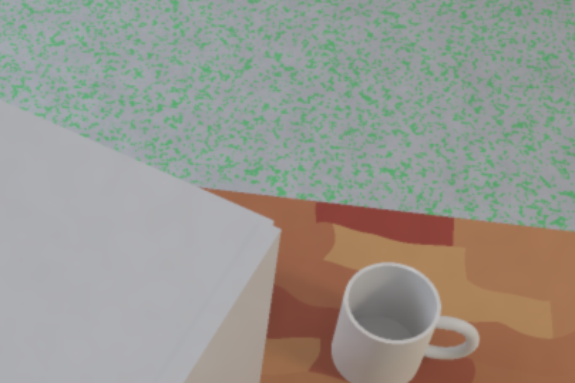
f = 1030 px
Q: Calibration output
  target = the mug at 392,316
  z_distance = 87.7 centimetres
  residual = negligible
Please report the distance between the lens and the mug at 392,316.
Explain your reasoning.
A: Depth ≈ 87.7 cm (your figure)
Answer: 87.7 cm
